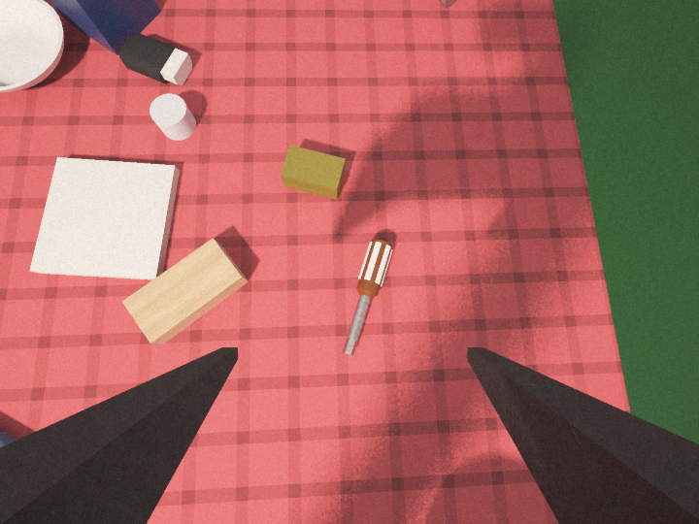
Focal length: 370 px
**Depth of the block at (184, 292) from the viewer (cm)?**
23.7

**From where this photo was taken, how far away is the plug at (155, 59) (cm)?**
27.6

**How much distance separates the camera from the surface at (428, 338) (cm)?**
25.7

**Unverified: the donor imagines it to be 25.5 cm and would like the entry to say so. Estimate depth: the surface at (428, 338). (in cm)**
25.7

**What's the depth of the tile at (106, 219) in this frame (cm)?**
25.5

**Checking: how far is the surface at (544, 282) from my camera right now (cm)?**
26.9

